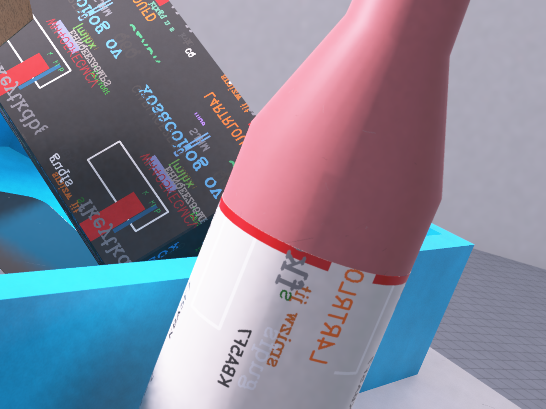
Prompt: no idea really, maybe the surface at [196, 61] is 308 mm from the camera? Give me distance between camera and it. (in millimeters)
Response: Roughly 606 mm

